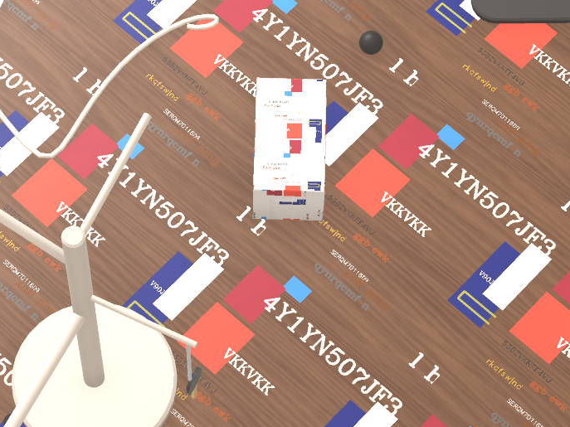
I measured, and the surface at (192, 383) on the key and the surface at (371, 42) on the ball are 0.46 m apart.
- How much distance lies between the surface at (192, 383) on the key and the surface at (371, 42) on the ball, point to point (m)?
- 0.46 m
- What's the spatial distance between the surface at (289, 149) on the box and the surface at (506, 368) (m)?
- About 0.3 m
